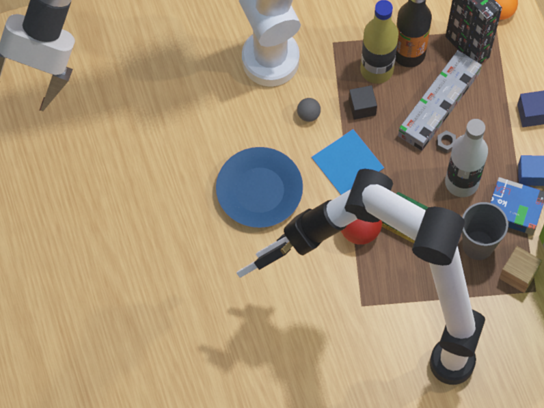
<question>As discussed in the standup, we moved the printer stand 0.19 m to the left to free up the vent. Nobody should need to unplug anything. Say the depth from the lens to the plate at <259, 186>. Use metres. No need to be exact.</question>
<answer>Approximately 2.9 m.</answer>
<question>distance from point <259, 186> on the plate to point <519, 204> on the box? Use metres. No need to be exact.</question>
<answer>Approximately 0.5 m.</answer>
